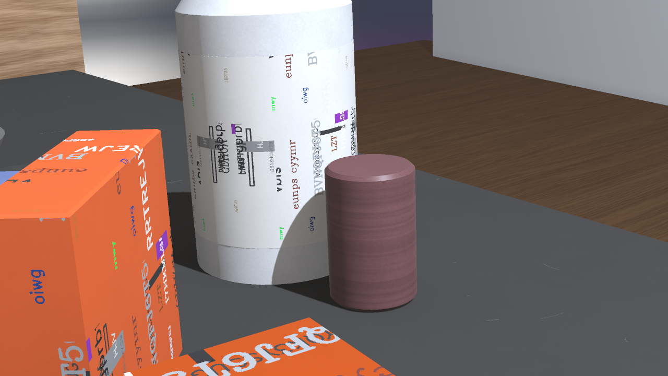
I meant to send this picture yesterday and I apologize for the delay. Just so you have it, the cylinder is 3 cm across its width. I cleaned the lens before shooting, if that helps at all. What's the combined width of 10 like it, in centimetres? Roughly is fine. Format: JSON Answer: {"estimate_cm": 30}
